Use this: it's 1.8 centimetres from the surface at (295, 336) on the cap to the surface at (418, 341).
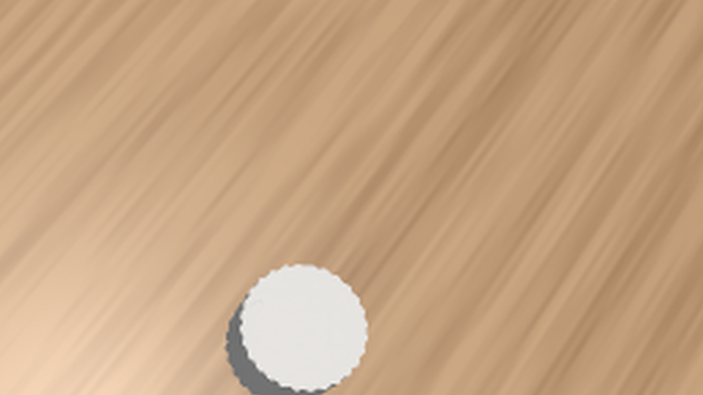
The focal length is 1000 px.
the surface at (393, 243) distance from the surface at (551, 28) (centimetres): 3.5
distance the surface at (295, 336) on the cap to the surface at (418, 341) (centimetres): 1.8
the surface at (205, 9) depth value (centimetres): 11.5
